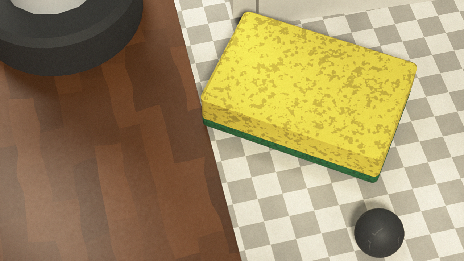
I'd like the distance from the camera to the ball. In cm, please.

44.1

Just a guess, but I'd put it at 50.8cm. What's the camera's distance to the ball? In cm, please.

44.1

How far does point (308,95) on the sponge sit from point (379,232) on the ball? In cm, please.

8.6

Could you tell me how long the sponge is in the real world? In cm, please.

10.4

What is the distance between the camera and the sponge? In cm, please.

48.1

